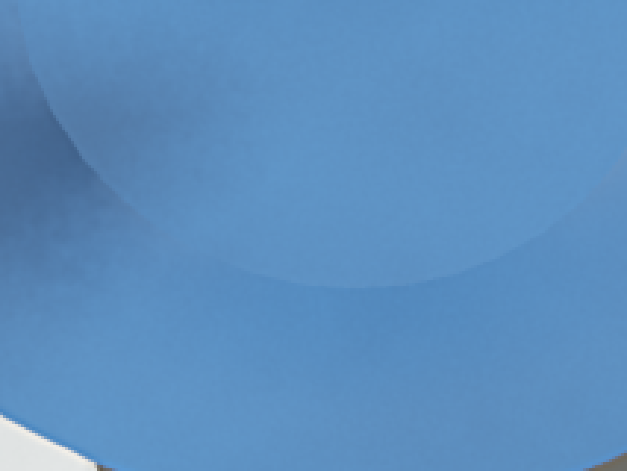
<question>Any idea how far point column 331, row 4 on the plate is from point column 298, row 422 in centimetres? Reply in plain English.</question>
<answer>Straight-line distance, point column 331, row 4 on the plate to point column 298, row 422: 6.6 cm.</answer>
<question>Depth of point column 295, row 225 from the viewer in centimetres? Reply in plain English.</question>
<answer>In camera coordinates, point column 295, row 225 has a depth of 17.7 cm.</answer>
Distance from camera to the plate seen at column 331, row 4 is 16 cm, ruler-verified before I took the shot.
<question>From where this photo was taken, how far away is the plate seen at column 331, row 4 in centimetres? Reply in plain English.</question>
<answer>The plate seen at column 331, row 4 sits 16 cm from the camera.</answer>
